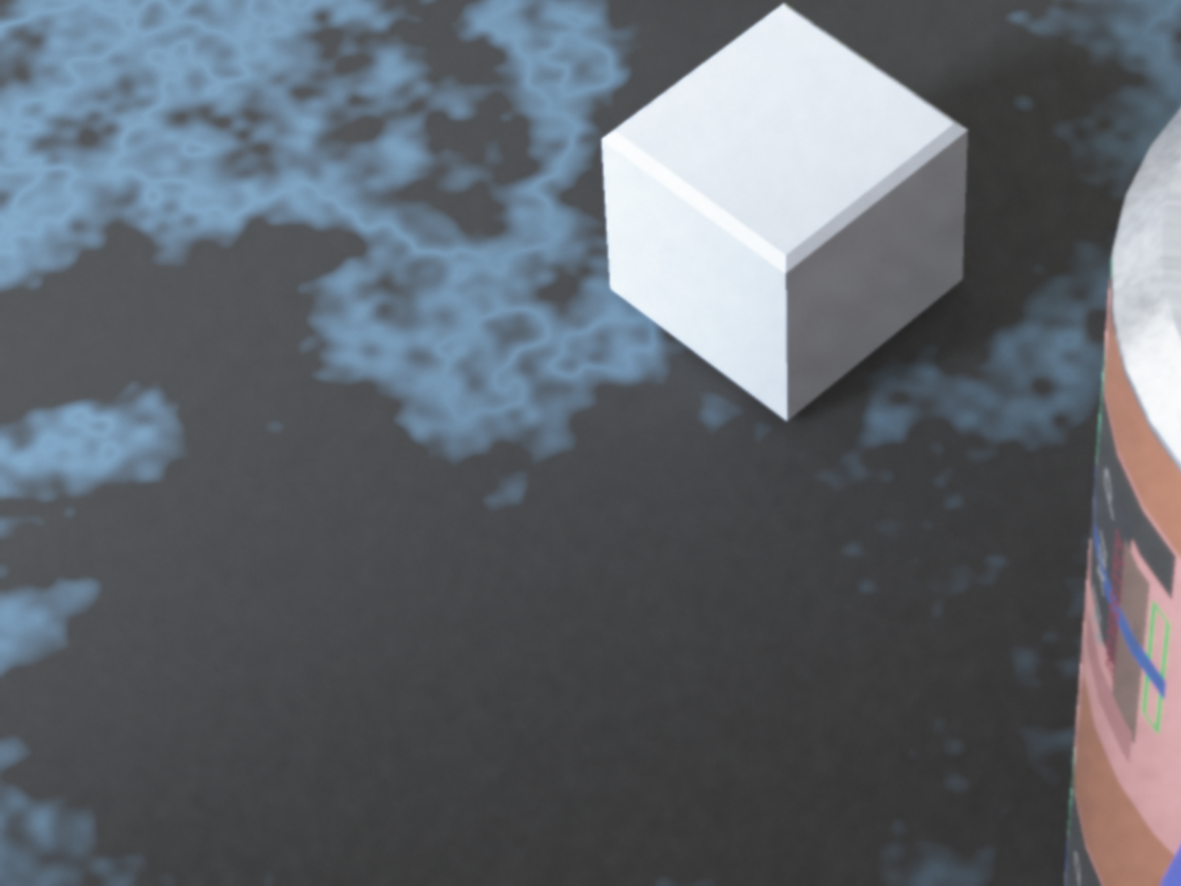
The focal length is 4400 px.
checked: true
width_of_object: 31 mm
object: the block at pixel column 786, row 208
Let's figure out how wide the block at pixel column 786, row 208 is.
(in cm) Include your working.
Real span = 3.1 cm, as given
So the width is 3.1 cm.
